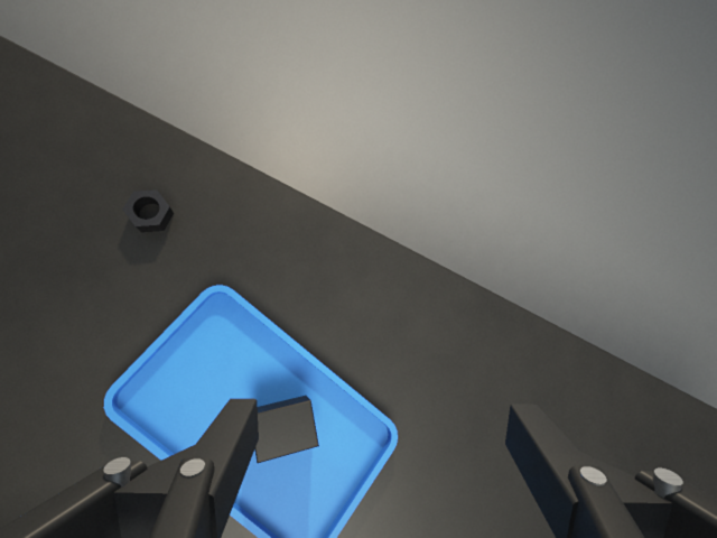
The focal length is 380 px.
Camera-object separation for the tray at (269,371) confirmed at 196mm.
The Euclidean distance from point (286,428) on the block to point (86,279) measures 123mm.
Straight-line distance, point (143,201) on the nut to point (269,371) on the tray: 109mm.
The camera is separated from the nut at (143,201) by 197mm.
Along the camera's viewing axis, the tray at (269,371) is 196mm out.
